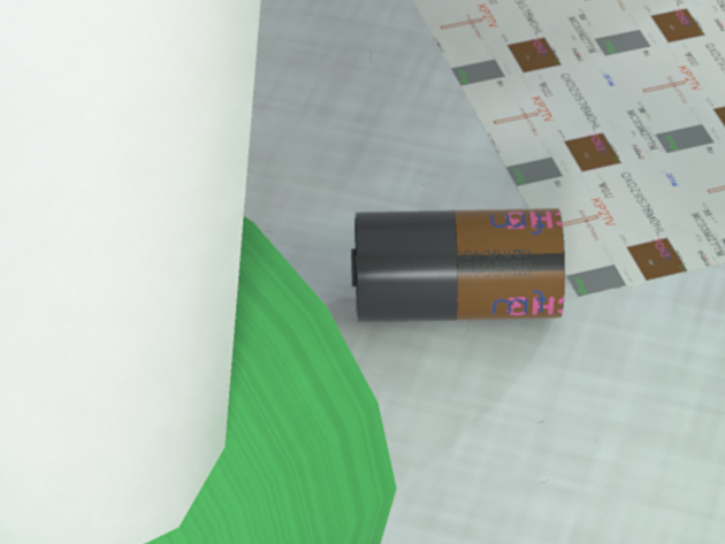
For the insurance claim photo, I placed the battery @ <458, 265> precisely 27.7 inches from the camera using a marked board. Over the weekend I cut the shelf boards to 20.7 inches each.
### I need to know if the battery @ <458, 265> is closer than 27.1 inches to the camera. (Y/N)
N.

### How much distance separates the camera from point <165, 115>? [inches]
The camera is 14.5 inches from point <165, 115>.

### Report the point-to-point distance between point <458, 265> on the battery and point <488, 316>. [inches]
It comes to 0.9 inches.

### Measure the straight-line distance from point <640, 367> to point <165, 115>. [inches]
It comes to 14.4 inches.

